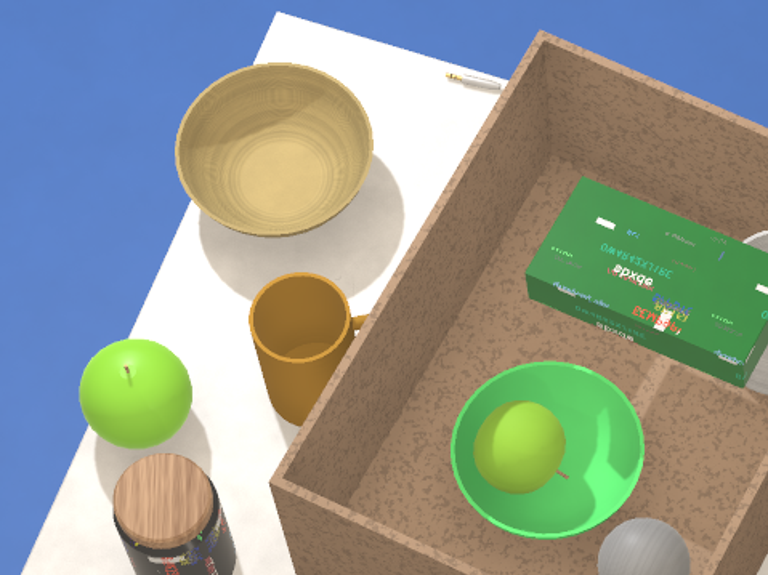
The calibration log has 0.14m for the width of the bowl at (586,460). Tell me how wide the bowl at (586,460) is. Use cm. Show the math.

Physical size ≈ 14.0 cm (from the question)
No estimate is needed, so the answer is 14.0 cm.
